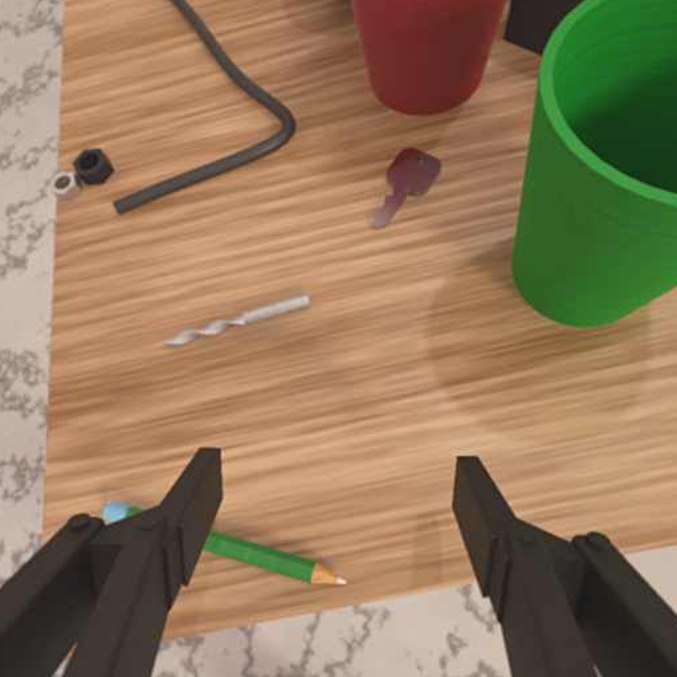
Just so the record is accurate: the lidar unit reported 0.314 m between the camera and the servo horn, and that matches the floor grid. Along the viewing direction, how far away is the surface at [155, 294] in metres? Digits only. 0.222
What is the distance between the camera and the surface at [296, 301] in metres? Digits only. 0.205
